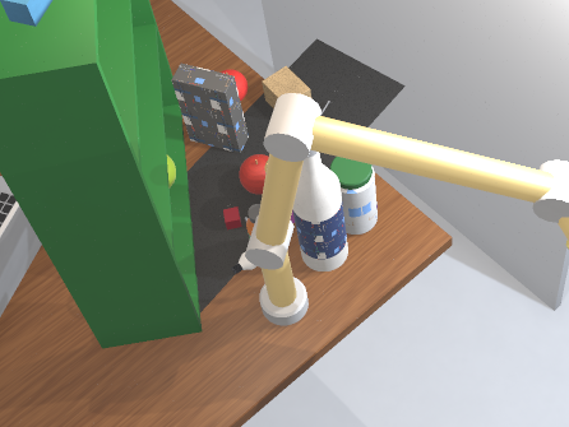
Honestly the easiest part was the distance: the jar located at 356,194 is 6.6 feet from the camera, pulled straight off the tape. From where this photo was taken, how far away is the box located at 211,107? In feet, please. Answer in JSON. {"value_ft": 7.1}
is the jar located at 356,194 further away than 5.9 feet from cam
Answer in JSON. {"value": true}
